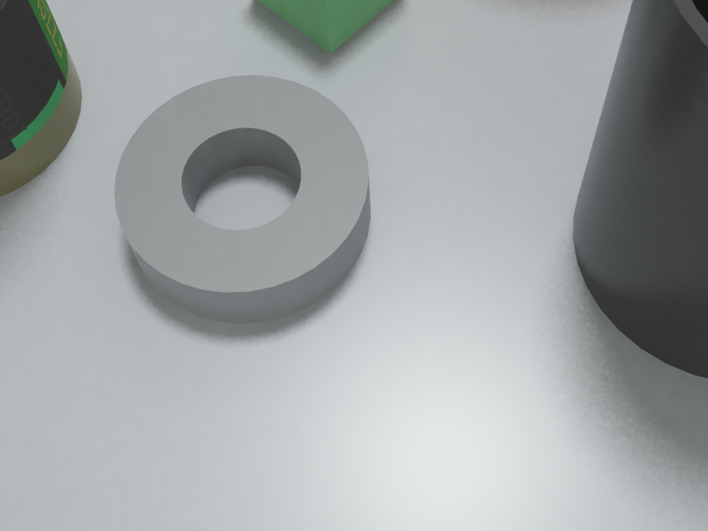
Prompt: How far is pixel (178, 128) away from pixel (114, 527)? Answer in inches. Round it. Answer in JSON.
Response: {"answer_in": 4}

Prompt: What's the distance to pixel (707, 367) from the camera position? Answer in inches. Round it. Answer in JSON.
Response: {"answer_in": 10}

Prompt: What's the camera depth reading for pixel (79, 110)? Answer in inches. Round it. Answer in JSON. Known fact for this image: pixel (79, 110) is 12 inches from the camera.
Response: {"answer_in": 12}

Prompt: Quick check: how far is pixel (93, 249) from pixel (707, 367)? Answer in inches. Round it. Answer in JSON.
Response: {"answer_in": 6}

